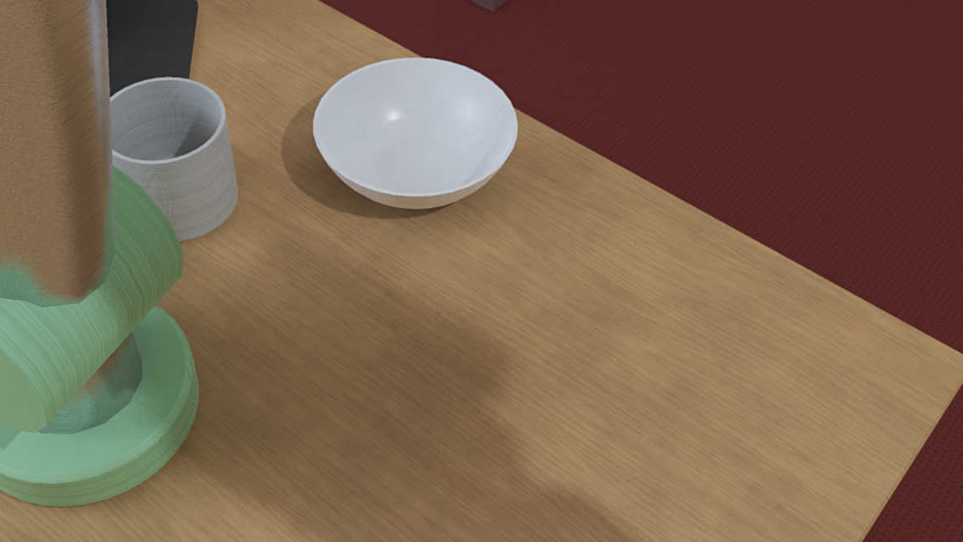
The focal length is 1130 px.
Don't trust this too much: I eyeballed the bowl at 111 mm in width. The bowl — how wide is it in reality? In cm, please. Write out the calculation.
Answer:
Depth ≈ 83.3 cm
Edge pixels: (314, 133), (516, 133)
Size in pixels = 516 − 314 = 202 px
True size = depth × size in pixels ÷ focal length = 83.3 × 202 ÷ 1130 = 14.9 cm
